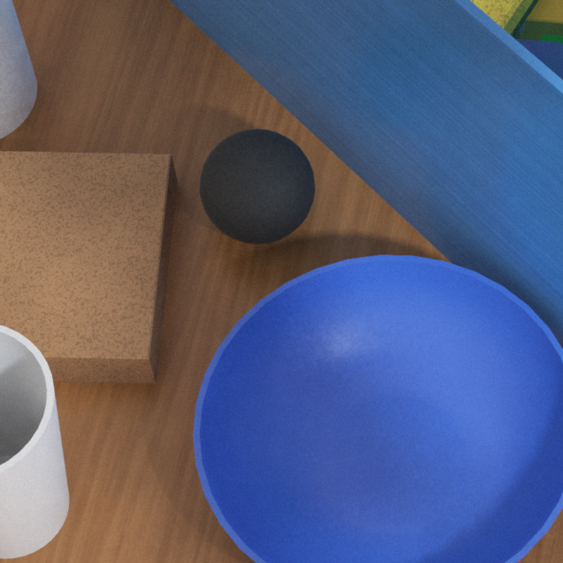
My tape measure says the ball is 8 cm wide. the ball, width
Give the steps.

Actual size ≈ 8.0 cm (from the question)
There's nothing to calculate: the width is 8.0 cm.
